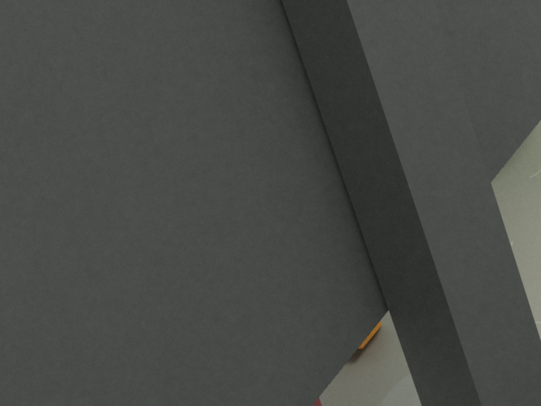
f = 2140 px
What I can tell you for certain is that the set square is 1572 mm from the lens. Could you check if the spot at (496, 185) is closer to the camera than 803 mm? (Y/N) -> N
